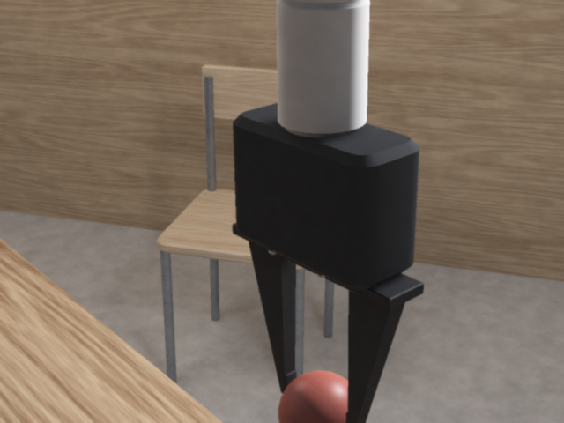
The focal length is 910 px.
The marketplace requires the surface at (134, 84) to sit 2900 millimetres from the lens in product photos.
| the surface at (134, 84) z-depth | 3402 millimetres. |
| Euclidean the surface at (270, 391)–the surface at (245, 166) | 2242 millimetres. |
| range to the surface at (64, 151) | 3600 millimetres. |
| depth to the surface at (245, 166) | 435 millimetres. |
